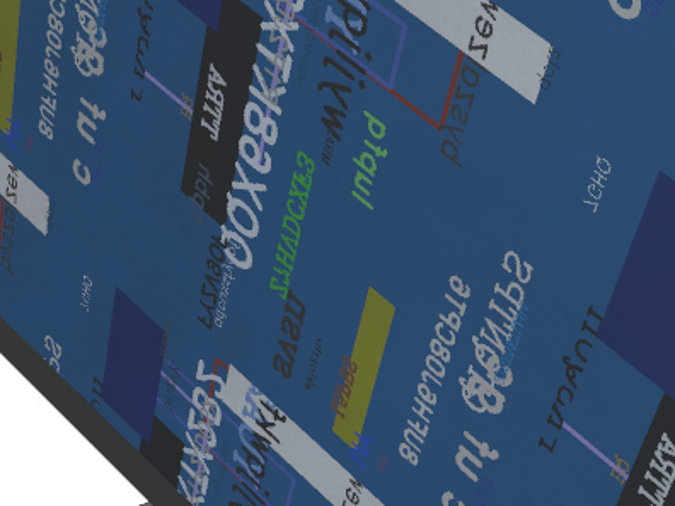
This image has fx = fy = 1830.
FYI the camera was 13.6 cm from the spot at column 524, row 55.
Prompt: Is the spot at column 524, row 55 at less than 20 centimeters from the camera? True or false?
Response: true

